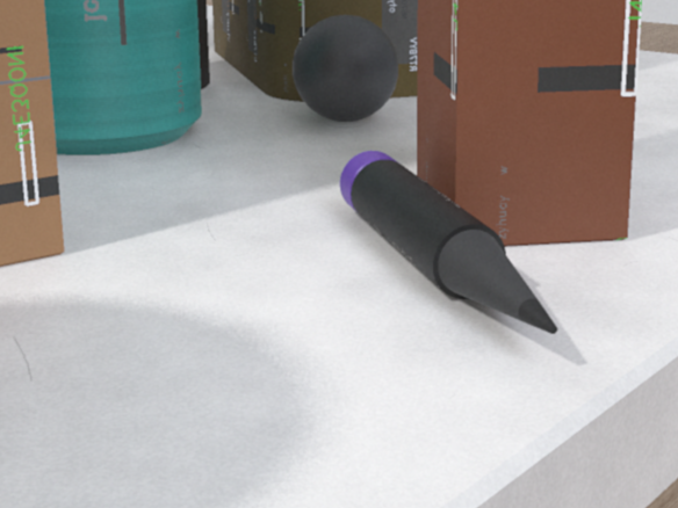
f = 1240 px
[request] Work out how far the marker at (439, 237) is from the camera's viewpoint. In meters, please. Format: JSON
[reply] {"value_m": 0.237}
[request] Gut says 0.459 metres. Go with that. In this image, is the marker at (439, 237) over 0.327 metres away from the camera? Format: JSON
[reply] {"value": false}
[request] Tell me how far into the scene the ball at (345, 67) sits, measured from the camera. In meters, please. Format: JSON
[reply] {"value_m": 0.373}
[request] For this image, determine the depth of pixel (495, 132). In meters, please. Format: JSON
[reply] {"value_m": 0.262}
